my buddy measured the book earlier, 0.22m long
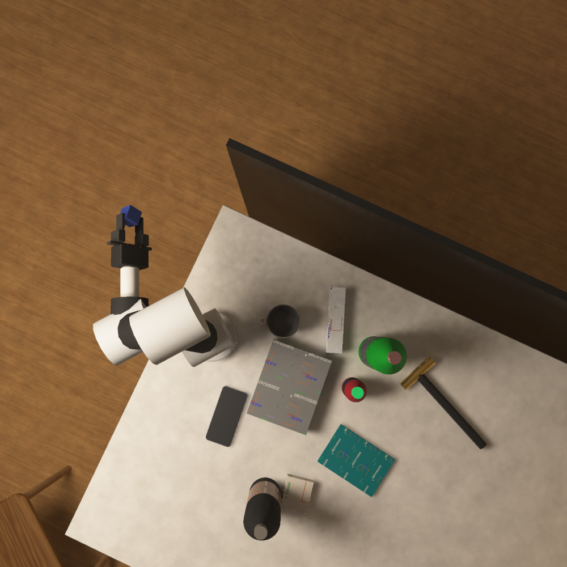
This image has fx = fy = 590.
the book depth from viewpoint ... 2.02m
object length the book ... 0.22m
